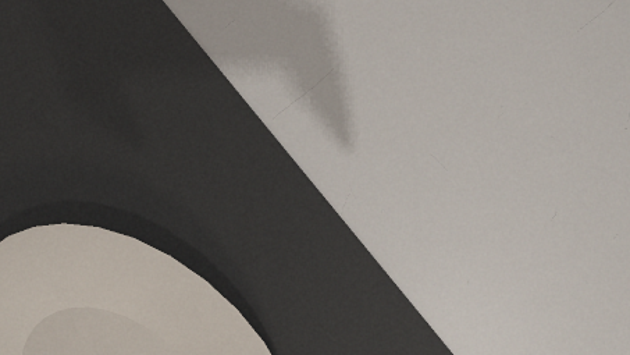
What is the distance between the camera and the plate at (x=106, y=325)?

about 0.238 m

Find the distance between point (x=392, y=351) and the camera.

about 0.236 m

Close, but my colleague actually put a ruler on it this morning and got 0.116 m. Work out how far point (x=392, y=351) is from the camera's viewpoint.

0.116 m

